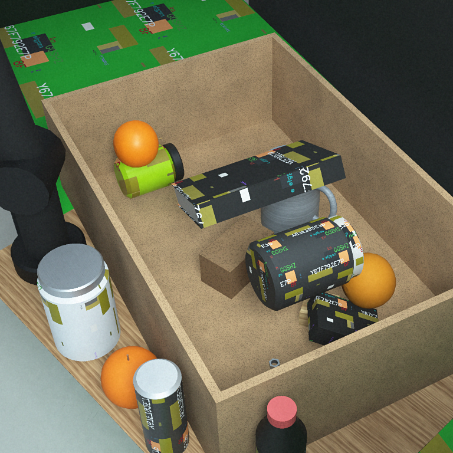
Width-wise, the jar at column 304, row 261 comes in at 85mm.
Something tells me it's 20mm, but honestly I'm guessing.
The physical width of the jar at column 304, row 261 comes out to 85mm.
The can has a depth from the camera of 843mm.
